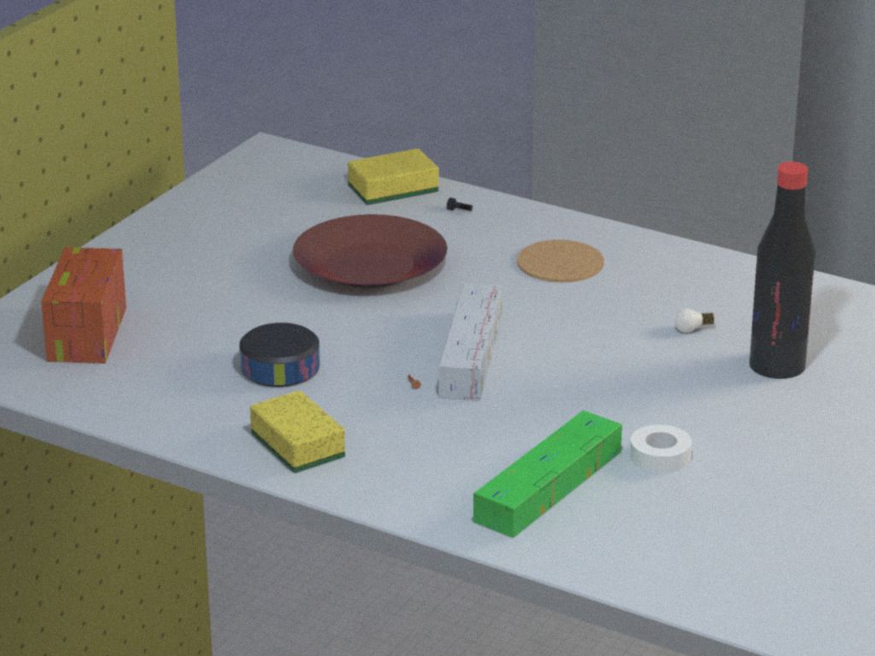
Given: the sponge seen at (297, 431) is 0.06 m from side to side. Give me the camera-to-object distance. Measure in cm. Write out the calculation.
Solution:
Physical size = 6.0 cm, as given
Endpoints: (275, 455), (320, 407)
Size in pixels = sqrt((320 - 275)^2 + (455 - 407)^2) = 66 px
Focal length: about 2430 px
Distance = focal length * physical size / size in pixels = 2430 * 6.0 / 66 = 220.9 cm
